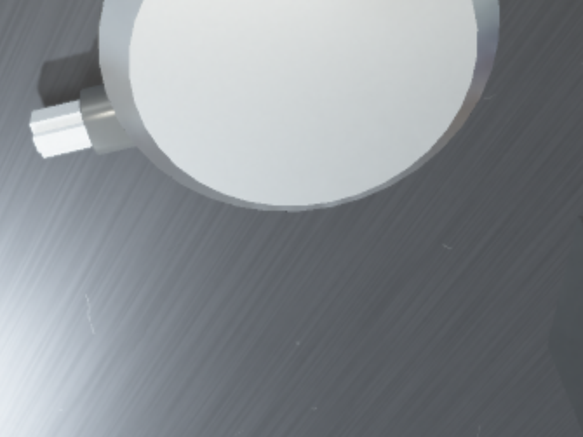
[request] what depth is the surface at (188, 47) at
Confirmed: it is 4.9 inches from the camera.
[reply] 4.9 inches
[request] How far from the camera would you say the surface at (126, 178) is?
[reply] 11.7 inches
